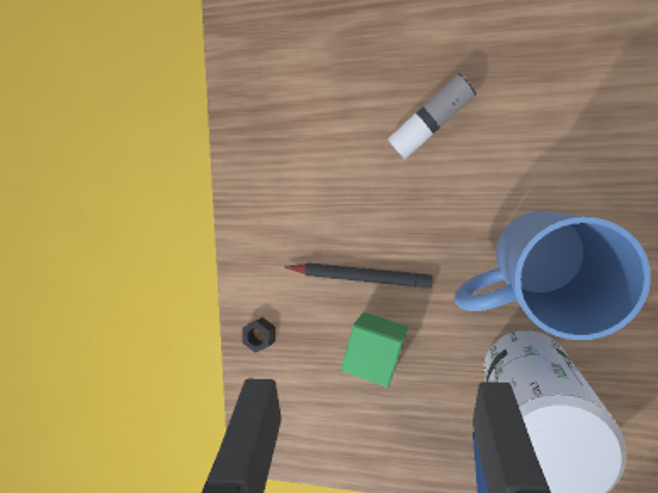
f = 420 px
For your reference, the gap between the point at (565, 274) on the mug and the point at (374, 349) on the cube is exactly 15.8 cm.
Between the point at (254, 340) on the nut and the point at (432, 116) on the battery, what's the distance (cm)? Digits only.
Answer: 24.7
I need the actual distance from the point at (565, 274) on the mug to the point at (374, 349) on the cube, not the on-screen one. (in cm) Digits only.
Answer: 15.8
